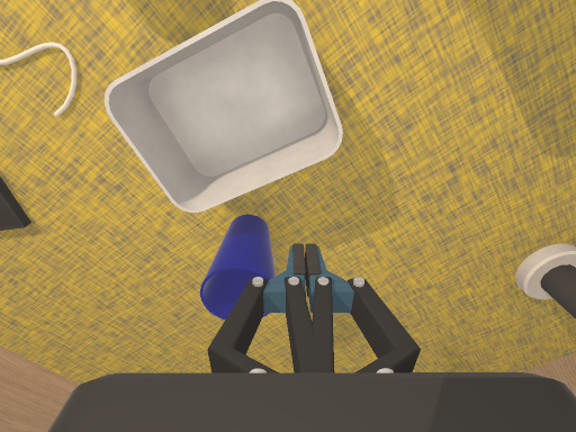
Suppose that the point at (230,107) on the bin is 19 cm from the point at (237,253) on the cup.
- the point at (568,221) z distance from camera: 49 cm
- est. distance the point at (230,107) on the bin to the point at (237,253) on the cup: 19 cm
